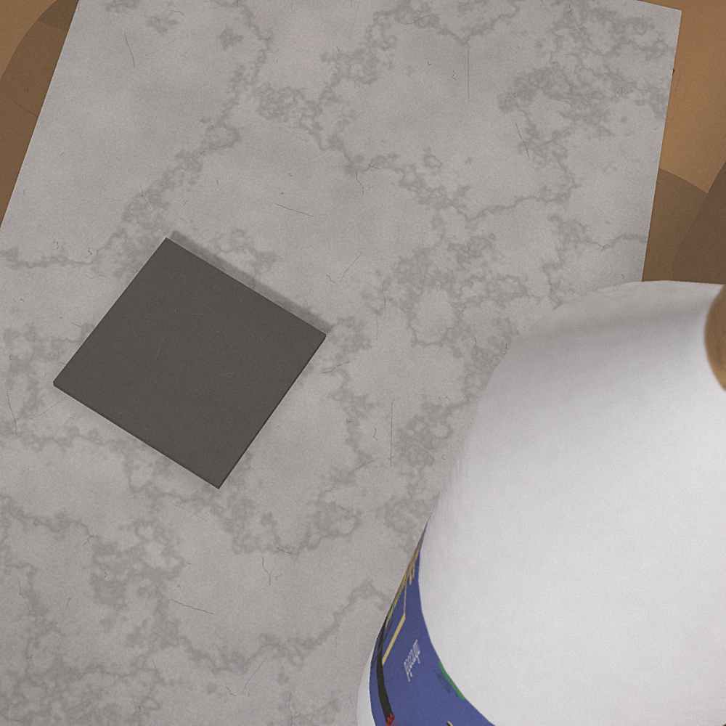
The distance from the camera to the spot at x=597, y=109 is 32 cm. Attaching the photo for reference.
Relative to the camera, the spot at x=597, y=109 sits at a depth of 32 cm.
